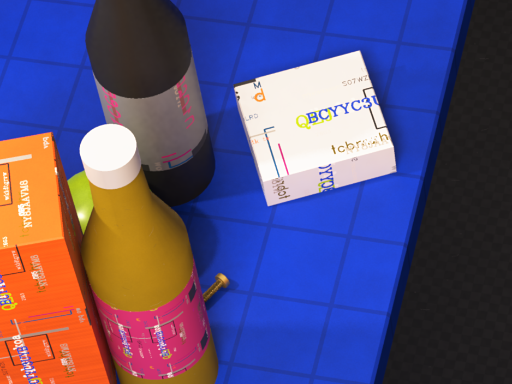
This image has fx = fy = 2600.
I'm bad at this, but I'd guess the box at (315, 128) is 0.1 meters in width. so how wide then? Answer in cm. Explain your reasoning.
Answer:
Depth ≈ 159.8 cm
Opposite edges: (249, 145), (380, 110)
Size in pixels = √((380 − 249)² + (145 − 110)²) = 136 px
Physical size = depth × size in pixels / focal length = 159.8 × 136 / 2600 = 8.4 cm
